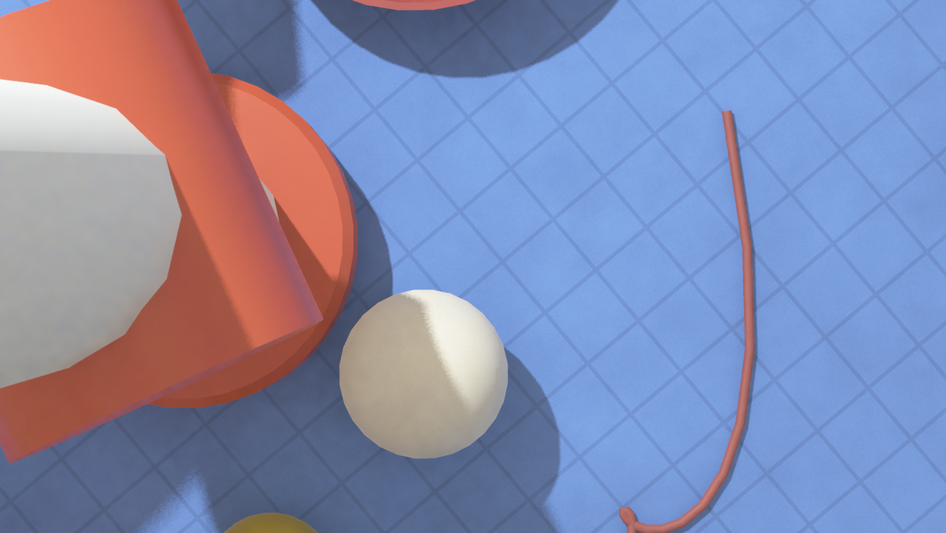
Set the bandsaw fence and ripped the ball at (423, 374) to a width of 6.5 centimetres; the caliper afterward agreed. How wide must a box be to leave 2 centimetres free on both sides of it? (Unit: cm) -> 10.5
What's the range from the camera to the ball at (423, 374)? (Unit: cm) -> 65.1
